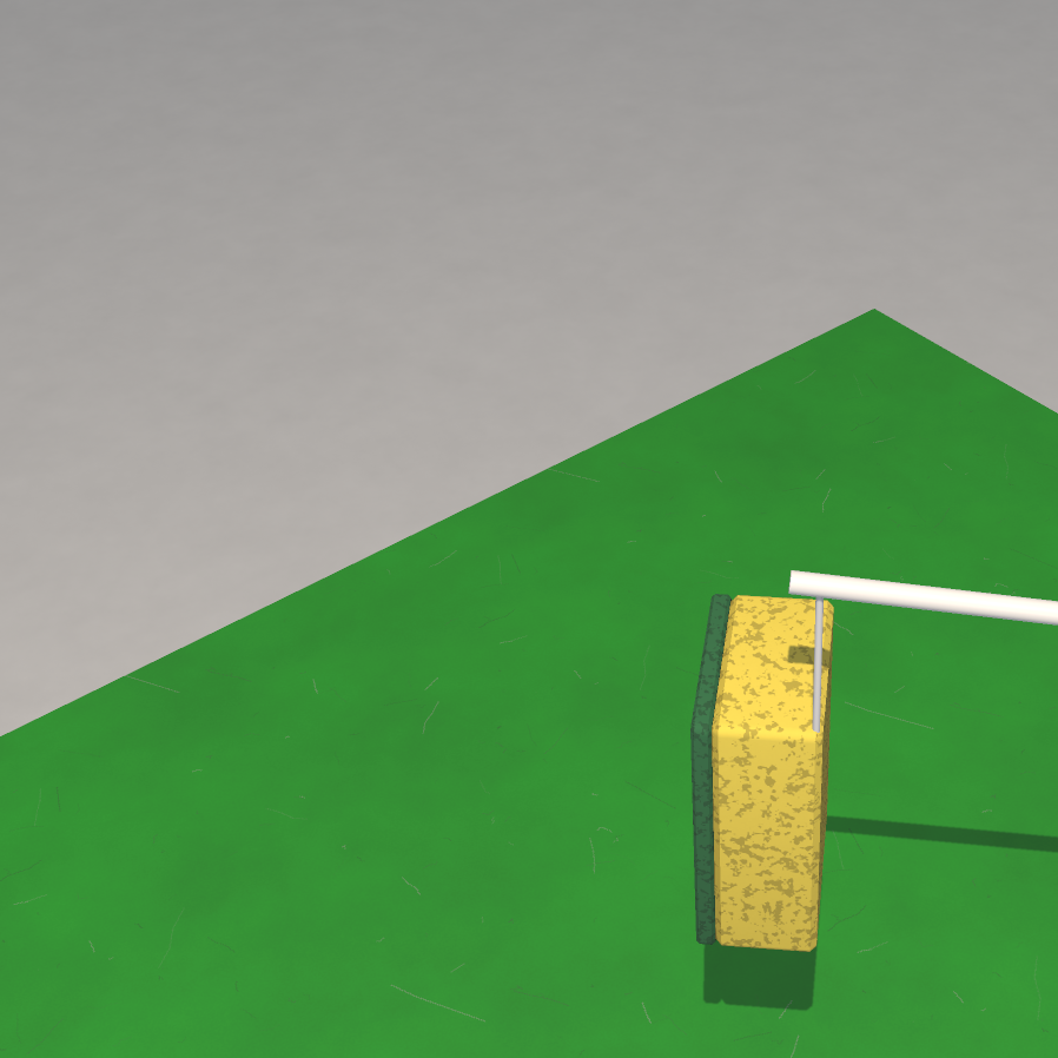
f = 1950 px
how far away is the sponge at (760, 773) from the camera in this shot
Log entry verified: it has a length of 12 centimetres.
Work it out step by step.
Actual size: about 12.0 cm (your figure)
Edge pixels: (753, 946), (764, 596)
Size in pixels = sqrt((764 - 753)^2 + (946 - 596)^2) = 350 px
Depth = focal length * actual size / size in pixels = 1950 * 12.0 / 350 = 66.9 cm
